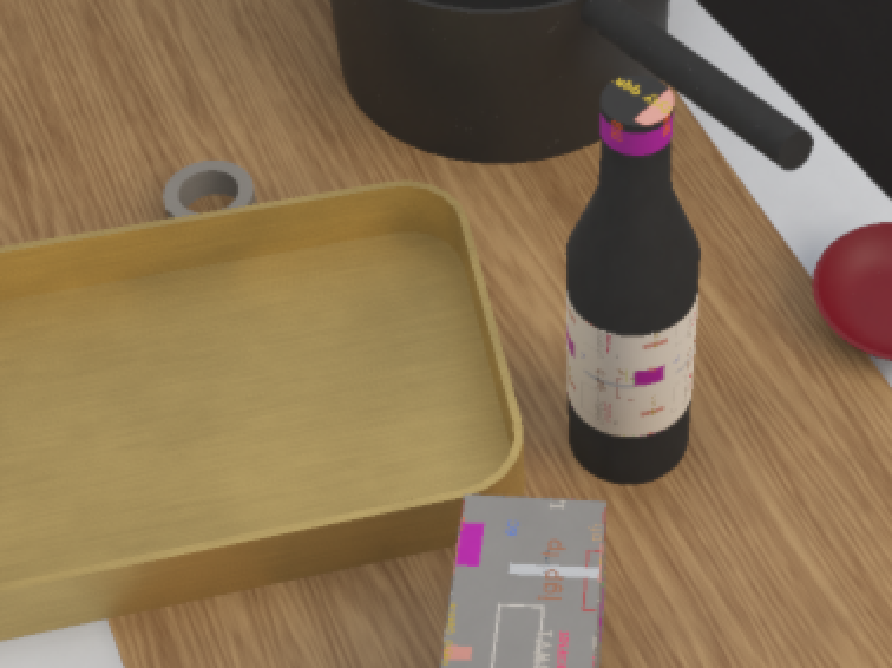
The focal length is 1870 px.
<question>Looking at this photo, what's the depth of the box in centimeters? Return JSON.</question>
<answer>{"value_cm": 76.3}</answer>
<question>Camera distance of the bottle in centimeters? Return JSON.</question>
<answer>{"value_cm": 80.8}</answer>
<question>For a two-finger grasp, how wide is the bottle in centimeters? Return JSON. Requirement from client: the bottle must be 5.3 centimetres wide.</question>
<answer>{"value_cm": 5.7}</answer>
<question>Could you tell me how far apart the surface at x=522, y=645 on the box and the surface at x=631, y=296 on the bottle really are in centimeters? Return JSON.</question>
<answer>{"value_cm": 15.4}</answer>
